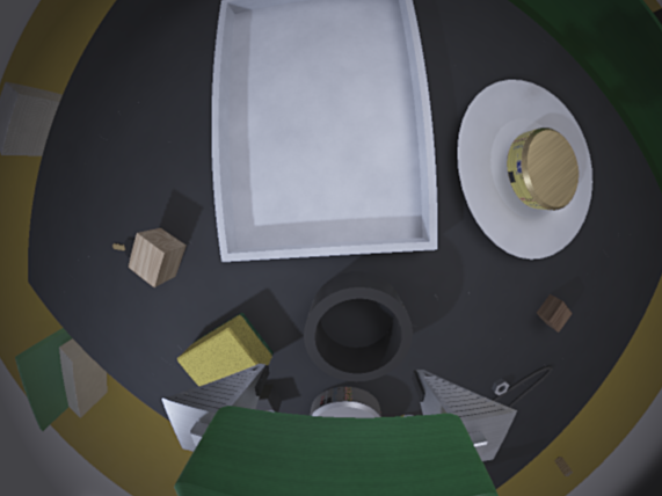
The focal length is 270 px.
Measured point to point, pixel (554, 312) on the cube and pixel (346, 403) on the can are 26 centimetres apart.
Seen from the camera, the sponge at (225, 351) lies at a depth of 24.3 centimetres.
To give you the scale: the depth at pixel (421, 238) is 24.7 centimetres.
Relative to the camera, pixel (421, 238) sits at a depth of 24.7 centimetres.
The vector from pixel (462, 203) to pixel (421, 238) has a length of 5.6 centimetres.
